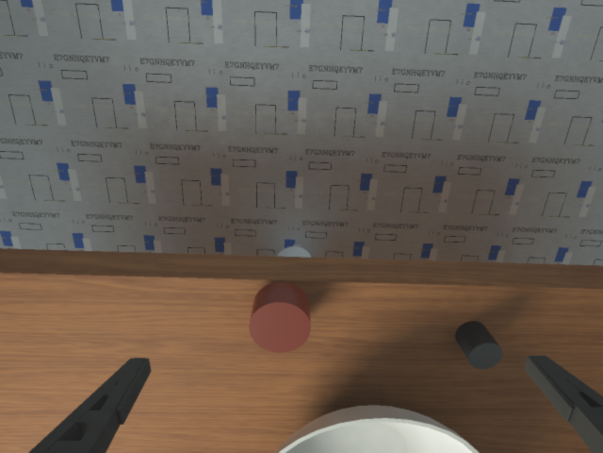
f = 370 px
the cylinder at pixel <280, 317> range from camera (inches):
8.3
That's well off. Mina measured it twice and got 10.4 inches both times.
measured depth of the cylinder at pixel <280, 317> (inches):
10.4
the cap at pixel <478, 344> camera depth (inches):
10.9
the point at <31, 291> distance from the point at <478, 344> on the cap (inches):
13.5
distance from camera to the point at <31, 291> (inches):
11.2
